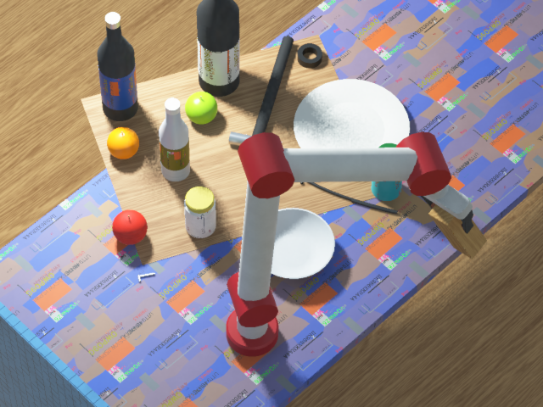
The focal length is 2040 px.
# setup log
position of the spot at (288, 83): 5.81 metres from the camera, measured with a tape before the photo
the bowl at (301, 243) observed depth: 5.51 metres
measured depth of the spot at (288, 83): 5.81 metres
